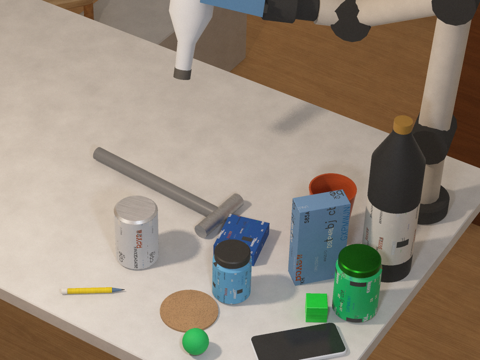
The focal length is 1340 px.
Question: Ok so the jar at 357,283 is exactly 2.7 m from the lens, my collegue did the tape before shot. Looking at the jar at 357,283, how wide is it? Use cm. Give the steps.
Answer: Distance from the camera ≈ 270.0 cm, as given
Endpoints: (334, 280), (380, 285)
Apparent size = sqrt((380 - 334)^2 + (285 - 280)^2) = 46 px
Physical size = distance from the camera * apparent size / focal length = 270.0 * 46 / 1340 = 9.3 cm
